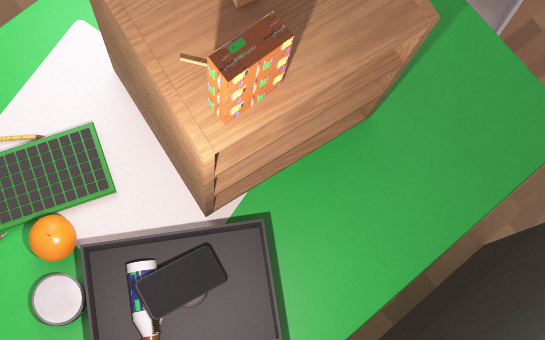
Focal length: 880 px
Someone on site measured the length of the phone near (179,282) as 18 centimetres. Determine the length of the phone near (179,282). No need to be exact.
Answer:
According to the information above, 18 centimetres.
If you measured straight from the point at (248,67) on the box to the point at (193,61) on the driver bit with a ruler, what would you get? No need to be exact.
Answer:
I get 24 centimetres.
